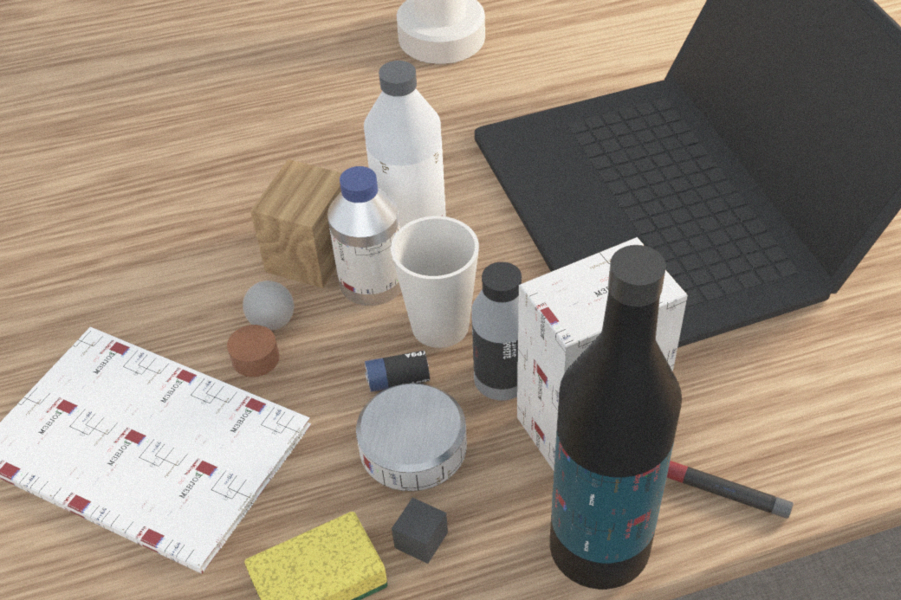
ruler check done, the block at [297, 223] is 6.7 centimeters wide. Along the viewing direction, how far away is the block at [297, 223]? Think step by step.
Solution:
Actual size = 6.7 cm (as stated)
Endpoints: (253, 220), (328, 225)
Size in pixels = sqrt((328 - 253)**2 + (225 - 220)**2) = 75 px
Focal length ~ 1110 px
Distance from the camera = focal length * actual size / size in pixels = 1110 * 6.7 / 75 = 99.2 cm
